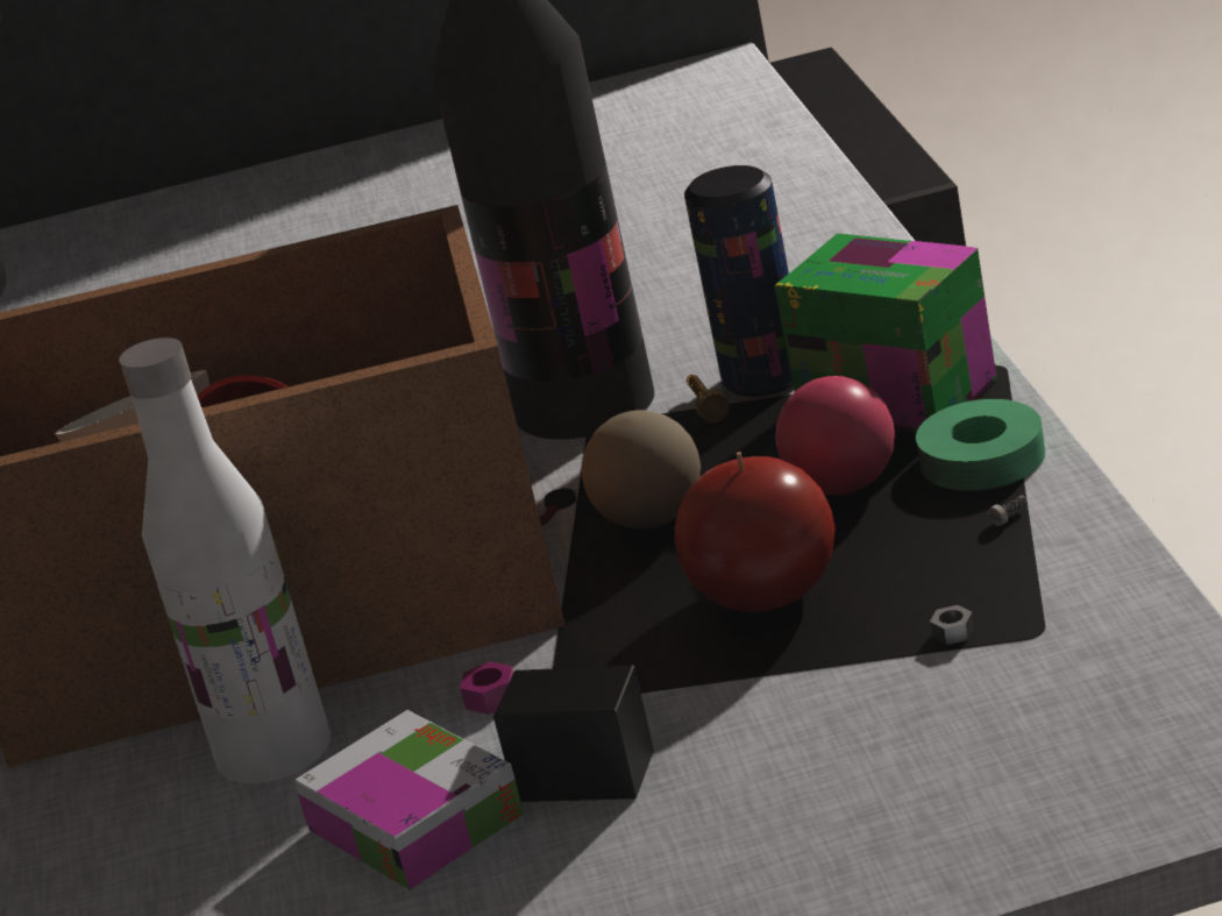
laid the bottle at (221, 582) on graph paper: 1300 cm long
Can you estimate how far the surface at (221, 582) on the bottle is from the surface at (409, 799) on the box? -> 14 cm
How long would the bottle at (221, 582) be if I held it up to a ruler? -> It looks closer to 24 cm, so I'd double-check that 1300 cm.
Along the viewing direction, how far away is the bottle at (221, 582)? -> 133 cm
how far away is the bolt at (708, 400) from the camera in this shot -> 164 cm
